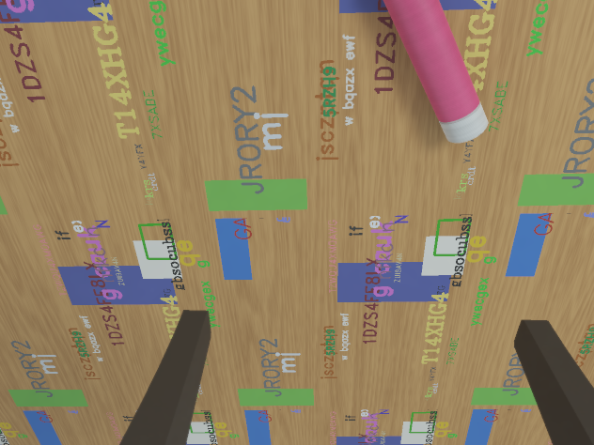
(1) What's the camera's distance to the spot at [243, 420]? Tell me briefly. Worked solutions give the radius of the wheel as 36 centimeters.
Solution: It's about 34.1 centimeters away.
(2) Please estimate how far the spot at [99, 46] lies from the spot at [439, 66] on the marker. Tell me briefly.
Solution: 14 centimeters or so.
